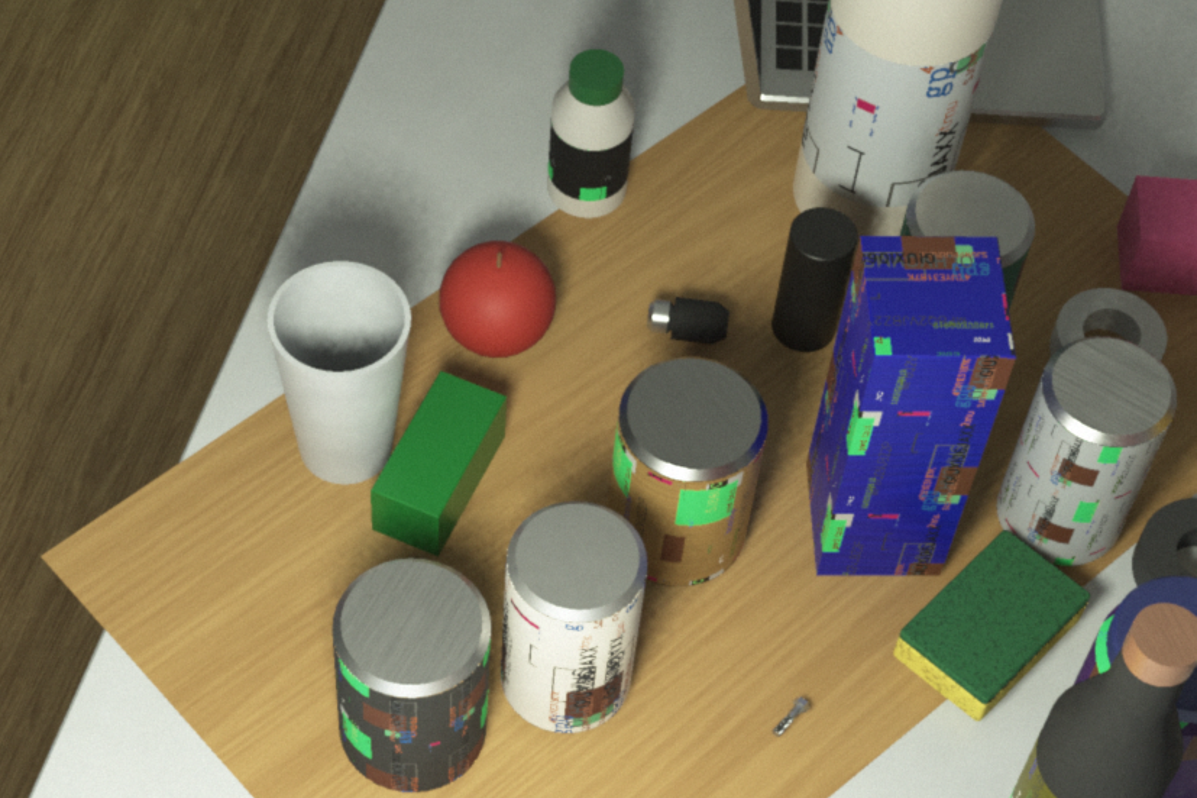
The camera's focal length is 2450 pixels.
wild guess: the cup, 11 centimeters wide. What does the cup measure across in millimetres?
64 mm
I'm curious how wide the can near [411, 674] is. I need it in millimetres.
71 mm
